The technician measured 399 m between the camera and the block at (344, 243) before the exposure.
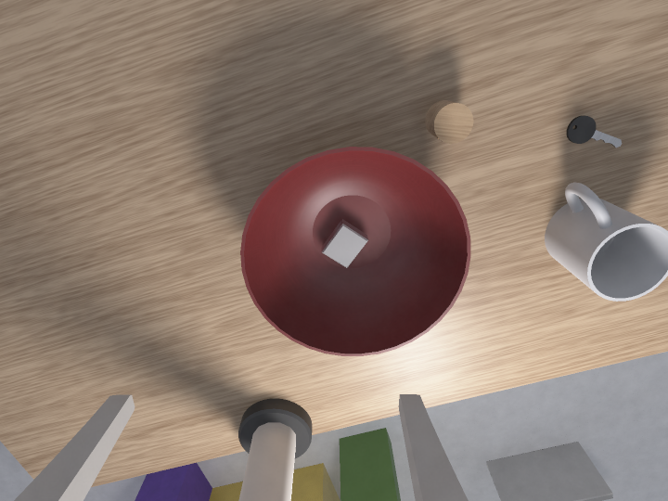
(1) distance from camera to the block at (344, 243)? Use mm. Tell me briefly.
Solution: Roughly 399 mm. The 399 m figure must have the wrong number or unit.
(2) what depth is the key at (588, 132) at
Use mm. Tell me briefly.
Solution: 376 mm, roughly.
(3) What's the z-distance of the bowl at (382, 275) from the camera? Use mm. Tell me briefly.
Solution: Depth: 426 mm.
